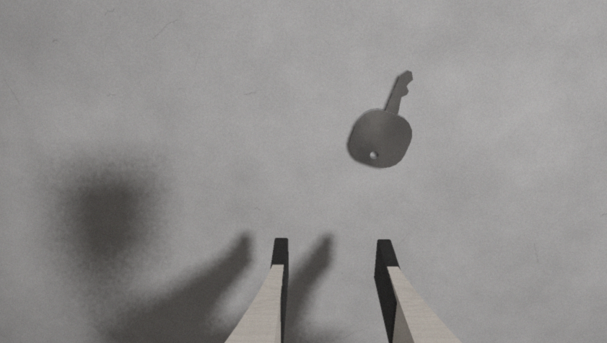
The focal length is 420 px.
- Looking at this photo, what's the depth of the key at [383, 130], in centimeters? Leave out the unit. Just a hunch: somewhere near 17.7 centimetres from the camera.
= 19.8
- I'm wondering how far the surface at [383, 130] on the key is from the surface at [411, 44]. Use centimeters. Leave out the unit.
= 4
